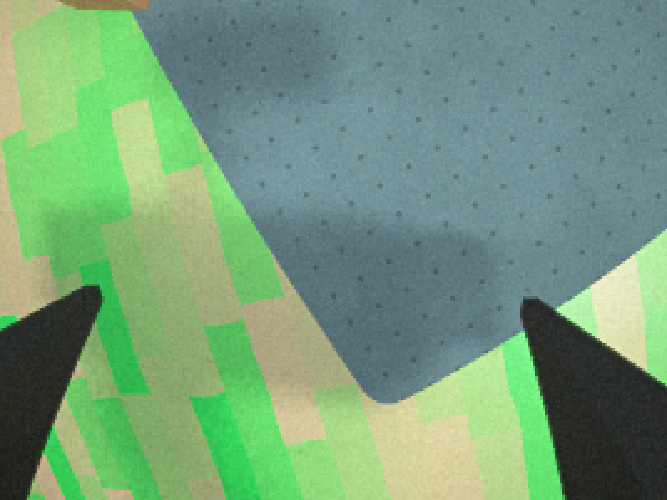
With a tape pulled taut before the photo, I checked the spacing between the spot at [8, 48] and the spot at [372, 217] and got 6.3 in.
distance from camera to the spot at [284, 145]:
5.5 in.
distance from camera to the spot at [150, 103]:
5.8 in.
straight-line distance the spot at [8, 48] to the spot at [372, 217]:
6.3 in.
